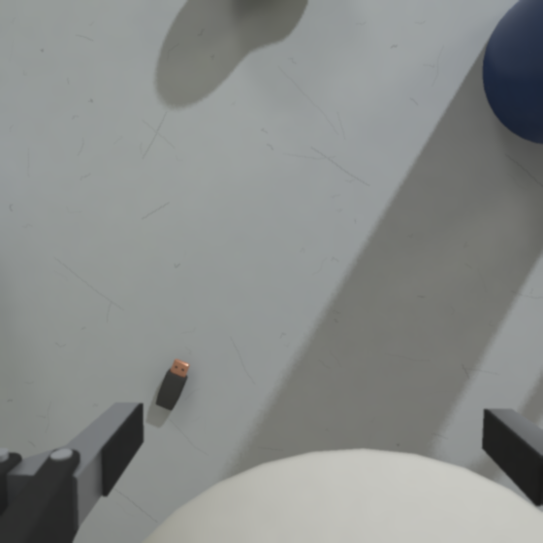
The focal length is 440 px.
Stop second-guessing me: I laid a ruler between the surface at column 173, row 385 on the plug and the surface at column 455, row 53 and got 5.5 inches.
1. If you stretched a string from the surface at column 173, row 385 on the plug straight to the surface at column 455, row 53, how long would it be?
5.5 inches
